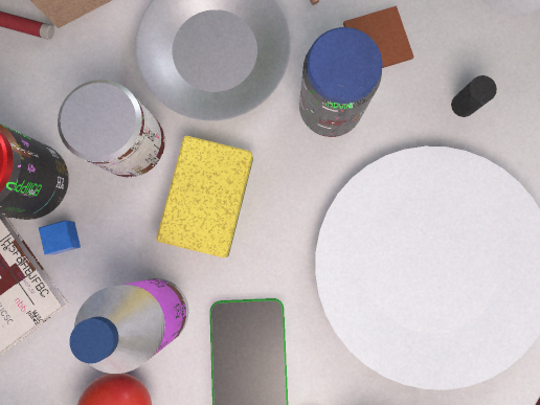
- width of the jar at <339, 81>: 2.5in
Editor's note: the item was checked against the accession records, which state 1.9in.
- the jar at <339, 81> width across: 1.9in
